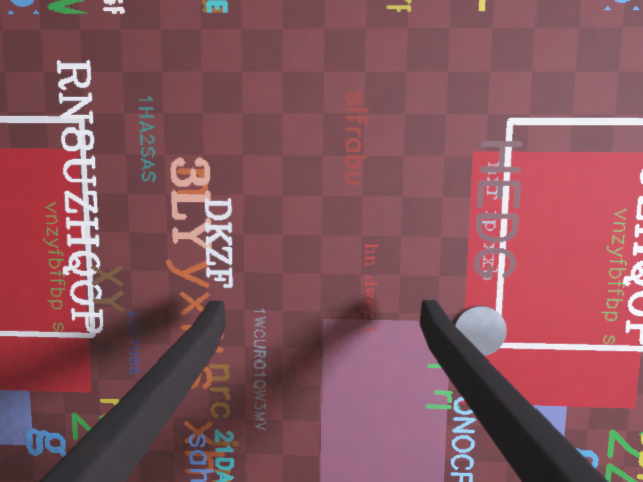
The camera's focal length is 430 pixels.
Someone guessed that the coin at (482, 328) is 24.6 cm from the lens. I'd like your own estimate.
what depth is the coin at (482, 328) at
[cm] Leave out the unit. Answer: 18.1
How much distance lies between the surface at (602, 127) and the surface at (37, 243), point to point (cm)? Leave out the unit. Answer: 24.2
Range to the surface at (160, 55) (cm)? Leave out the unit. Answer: 17.6
